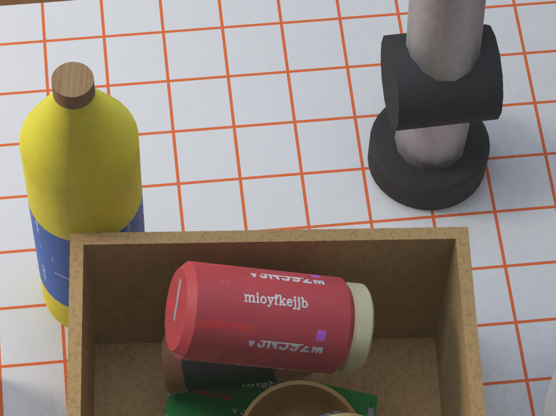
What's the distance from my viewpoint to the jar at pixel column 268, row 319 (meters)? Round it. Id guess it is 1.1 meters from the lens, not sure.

1.5

